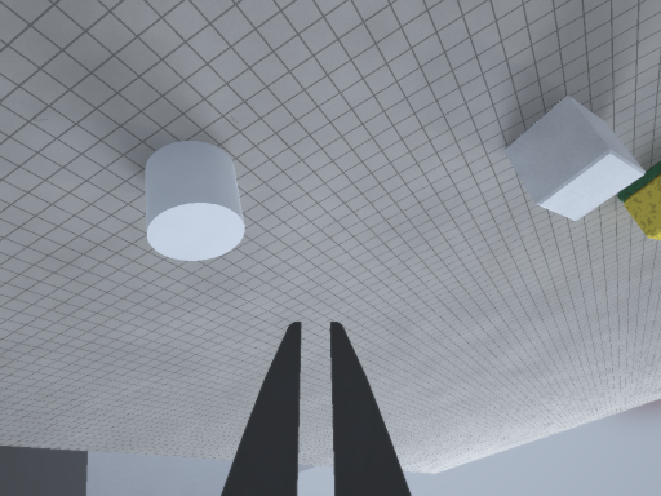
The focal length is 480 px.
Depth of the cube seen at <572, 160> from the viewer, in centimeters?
about 20 cm

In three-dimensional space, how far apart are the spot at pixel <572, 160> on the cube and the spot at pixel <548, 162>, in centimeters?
about 1.1 cm

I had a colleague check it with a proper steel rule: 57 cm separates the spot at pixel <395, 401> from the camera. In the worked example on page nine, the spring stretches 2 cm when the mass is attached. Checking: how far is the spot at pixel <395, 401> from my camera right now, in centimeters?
57 cm

